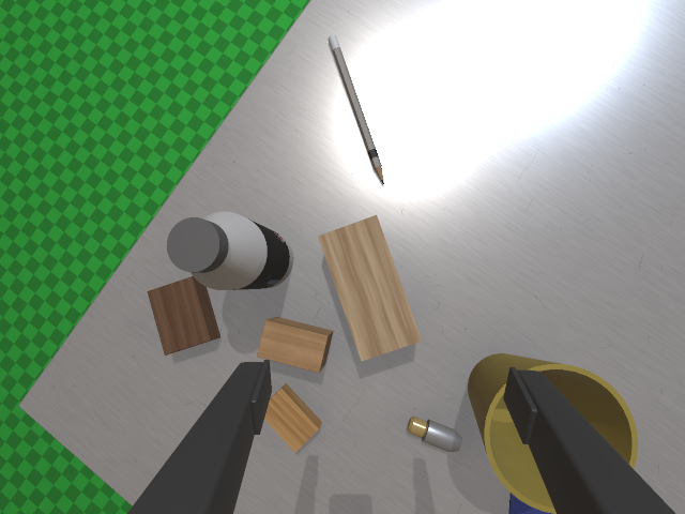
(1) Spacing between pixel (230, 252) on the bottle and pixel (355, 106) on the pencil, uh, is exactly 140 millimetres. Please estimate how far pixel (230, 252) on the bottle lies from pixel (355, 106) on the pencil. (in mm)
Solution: 140 millimetres
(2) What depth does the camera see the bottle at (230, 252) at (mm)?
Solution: 181 millimetres
